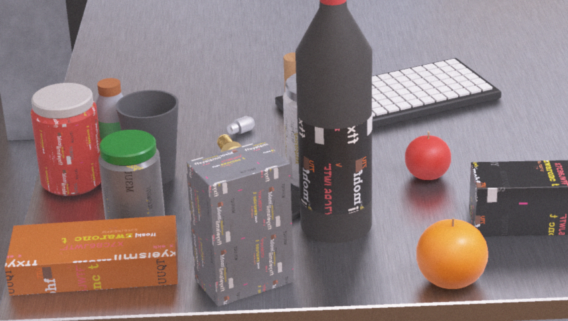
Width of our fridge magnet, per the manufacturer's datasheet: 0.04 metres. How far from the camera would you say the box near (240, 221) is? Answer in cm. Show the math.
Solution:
Physical span ≈ 11.3 cm
Edges: (190, 227), (291, 219)
Span in pixels = sqrt((291 - 190)^2 + (227 - 219)^2) = 101 px
Focal length ≈ 1280 px
Depth = focal length * physical span / span in pixels = 1280 * 11.3 / 101 = 143.2 cm
